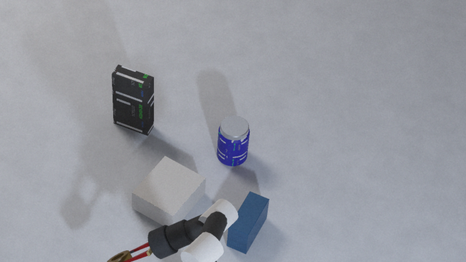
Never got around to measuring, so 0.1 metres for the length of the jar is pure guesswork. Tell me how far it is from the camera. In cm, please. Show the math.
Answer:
Real size ≈ 12.6 cm
Endpoints: (231, 166), (235, 115)
Apparent size = √((235 - 231)² + (166 - 115)²) = 51 px
Focal length ≈ 1160 px
Depth = focal length × real size / apparent size = 1160 × 12.6 / 51 = 286.6 cm
